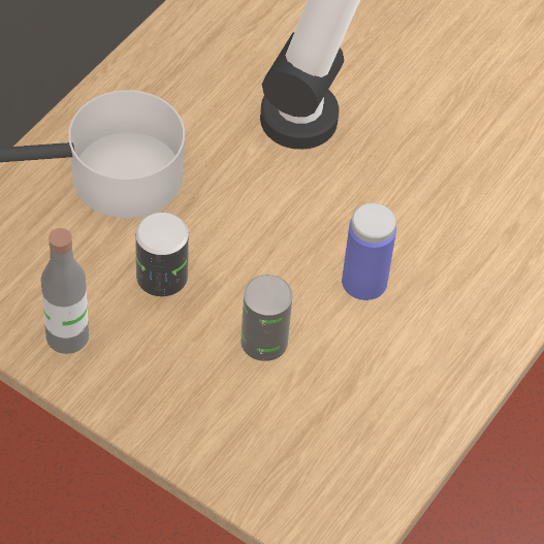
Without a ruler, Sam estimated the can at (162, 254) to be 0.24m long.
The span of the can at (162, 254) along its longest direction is 0.12m.
